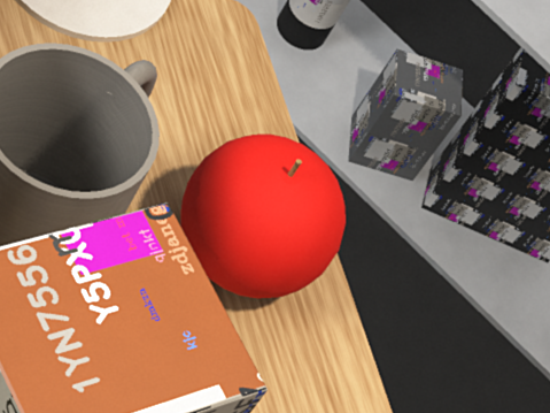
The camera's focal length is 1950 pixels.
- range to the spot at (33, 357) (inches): 22.8
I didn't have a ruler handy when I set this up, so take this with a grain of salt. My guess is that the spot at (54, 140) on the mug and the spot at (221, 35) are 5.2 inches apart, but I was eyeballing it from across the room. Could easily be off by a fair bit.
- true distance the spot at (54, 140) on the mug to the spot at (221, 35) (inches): 5.6
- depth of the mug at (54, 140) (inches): 33.5
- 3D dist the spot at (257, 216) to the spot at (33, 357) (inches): 10.3
